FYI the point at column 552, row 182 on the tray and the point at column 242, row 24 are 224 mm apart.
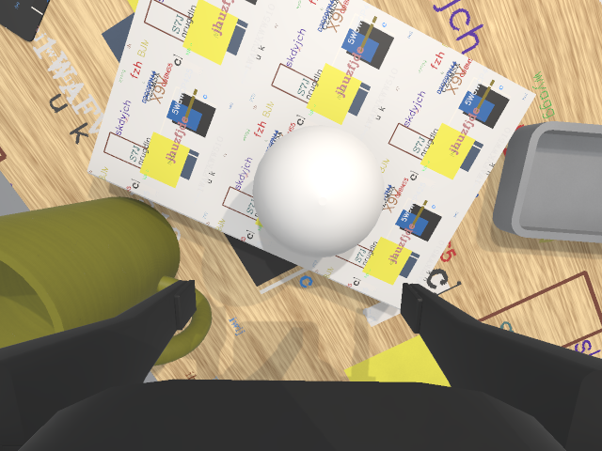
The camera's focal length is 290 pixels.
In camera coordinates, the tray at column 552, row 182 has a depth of 197 mm.
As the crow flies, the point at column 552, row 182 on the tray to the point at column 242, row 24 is 224 mm.
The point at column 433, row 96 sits 166 mm from the camera.
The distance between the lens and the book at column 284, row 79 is 164 mm.
